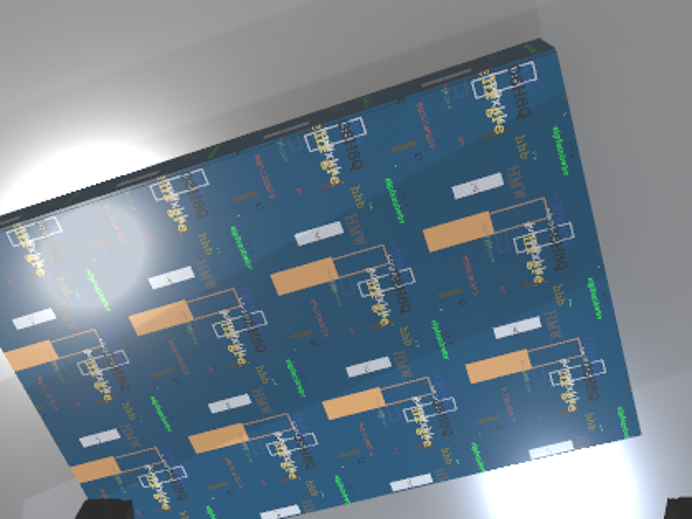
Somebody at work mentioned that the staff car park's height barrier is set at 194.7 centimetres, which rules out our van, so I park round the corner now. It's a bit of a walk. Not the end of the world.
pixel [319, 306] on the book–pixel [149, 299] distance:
5.9 centimetres.
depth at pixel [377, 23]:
23.8 centimetres.
